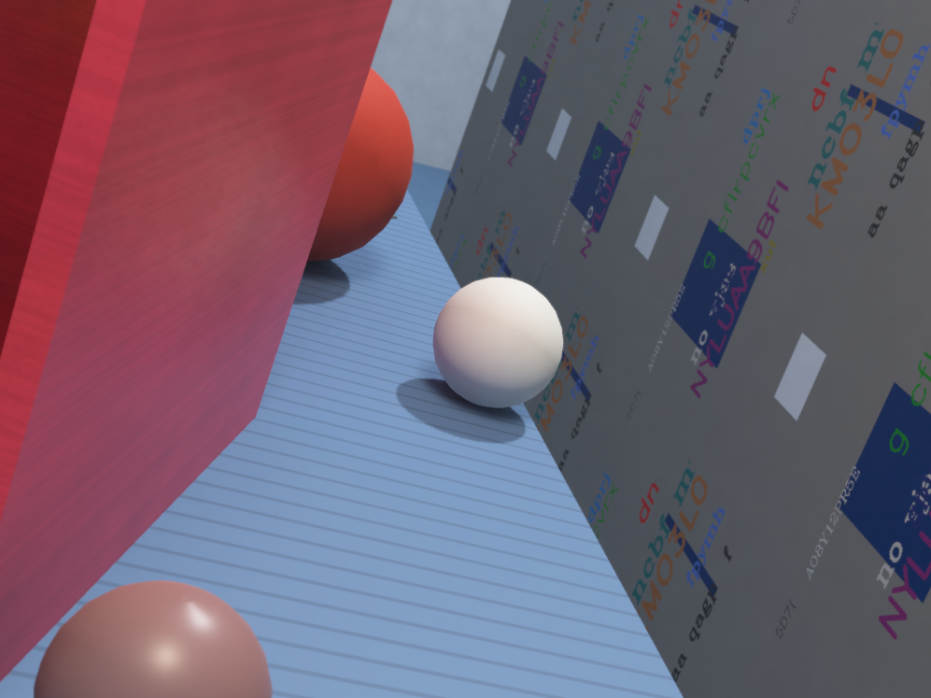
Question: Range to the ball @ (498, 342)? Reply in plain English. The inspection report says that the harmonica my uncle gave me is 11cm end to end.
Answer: Around 45.2cm.

